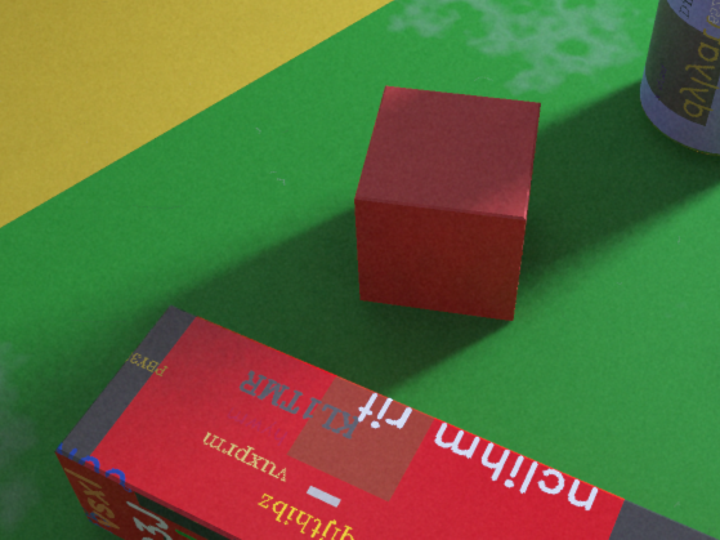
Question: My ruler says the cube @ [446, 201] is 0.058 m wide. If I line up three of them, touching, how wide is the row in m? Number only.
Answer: 0.174

